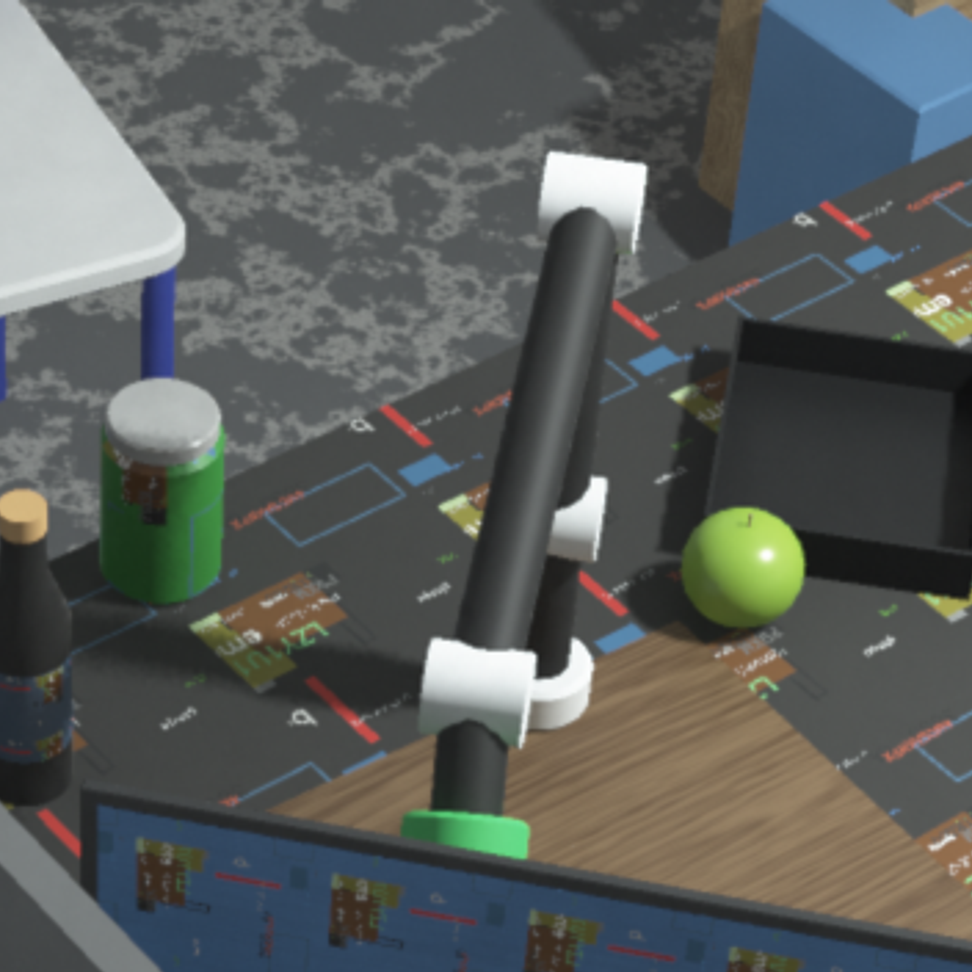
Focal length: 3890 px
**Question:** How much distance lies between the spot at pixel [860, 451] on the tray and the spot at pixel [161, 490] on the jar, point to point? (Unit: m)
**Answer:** 0.54 m.

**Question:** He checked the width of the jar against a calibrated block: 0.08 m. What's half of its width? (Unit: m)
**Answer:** 0.04 m.

